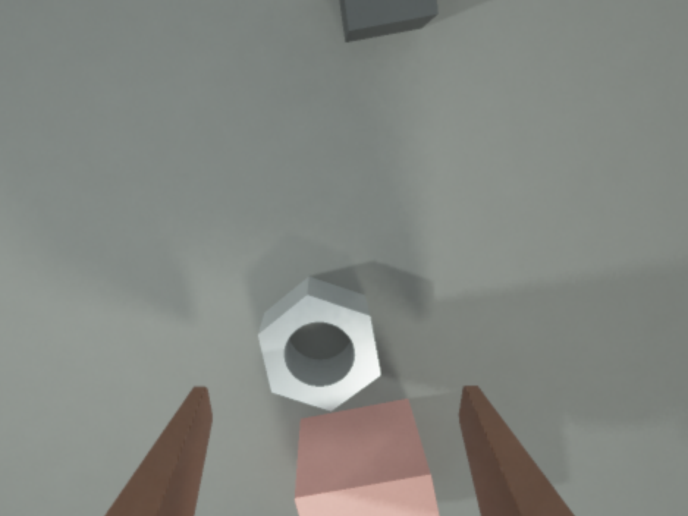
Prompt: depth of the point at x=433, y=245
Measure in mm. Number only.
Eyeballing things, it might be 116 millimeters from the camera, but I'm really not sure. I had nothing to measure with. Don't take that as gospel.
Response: 155

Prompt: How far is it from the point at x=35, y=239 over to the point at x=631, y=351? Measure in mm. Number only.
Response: 189

